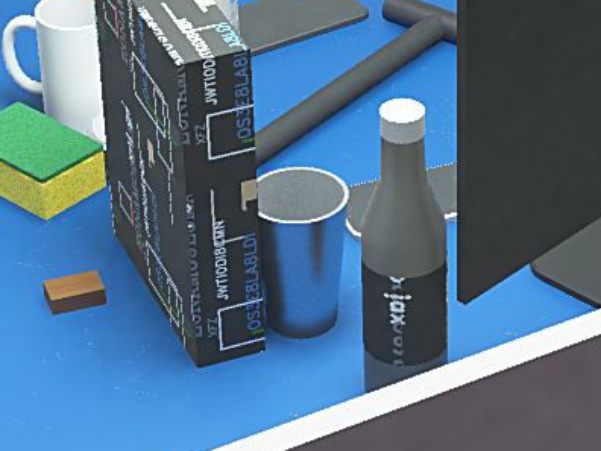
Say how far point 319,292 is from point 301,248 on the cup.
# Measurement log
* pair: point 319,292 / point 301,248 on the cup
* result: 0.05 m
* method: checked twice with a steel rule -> 0.05 m
